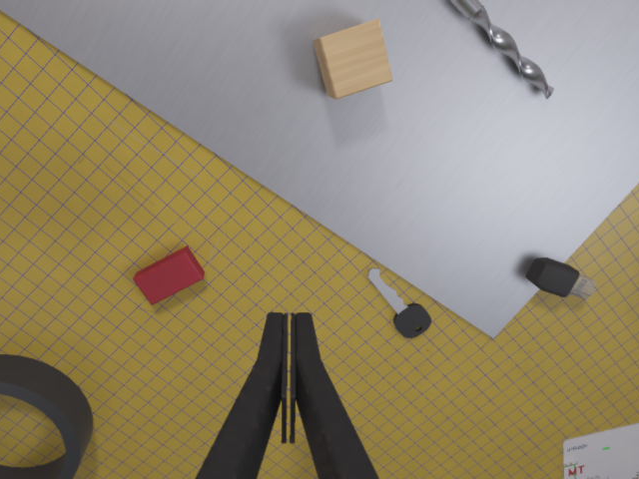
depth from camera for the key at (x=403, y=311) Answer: approx. 28.7 cm
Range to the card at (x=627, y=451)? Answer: approx. 35.3 cm
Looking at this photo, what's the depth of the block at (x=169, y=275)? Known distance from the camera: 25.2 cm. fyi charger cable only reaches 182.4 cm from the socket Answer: 25.2 cm
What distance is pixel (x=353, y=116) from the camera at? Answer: approx. 24.4 cm
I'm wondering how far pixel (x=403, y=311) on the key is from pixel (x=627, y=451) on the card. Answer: approx. 20.8 cm
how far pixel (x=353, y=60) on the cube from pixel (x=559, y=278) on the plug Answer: approx. 16.9 cm
